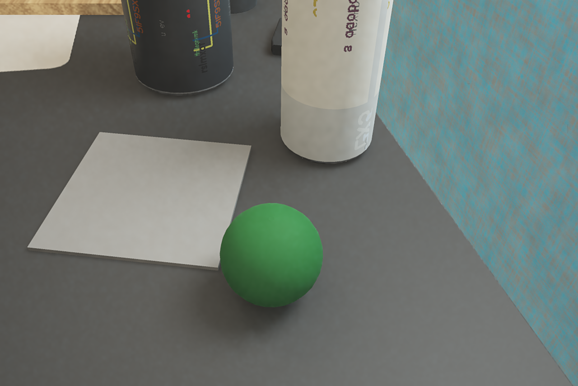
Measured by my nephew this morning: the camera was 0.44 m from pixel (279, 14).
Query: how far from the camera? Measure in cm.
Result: It's 44 centimeters.
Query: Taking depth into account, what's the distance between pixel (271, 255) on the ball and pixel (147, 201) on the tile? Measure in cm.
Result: It comes to 9.8 centimeters.
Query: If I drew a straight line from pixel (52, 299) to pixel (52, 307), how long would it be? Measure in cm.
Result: 0.4 centimeters
